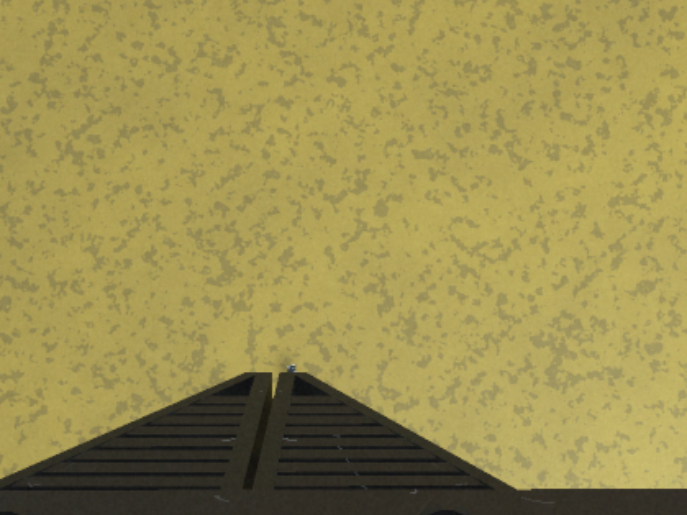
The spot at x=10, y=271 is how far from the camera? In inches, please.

~15.3 inches

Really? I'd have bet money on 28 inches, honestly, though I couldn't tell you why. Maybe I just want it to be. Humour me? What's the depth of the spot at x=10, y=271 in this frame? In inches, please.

~15.3 inches

